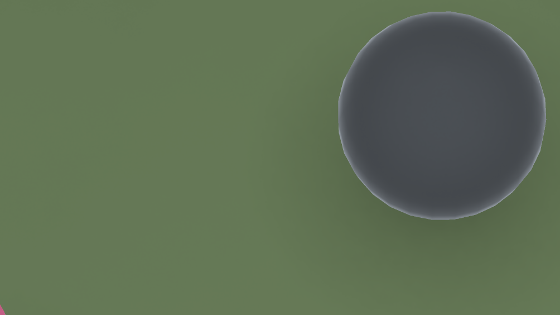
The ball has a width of 6.5 centimetres.
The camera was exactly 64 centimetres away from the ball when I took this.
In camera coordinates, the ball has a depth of 64 centimetres.
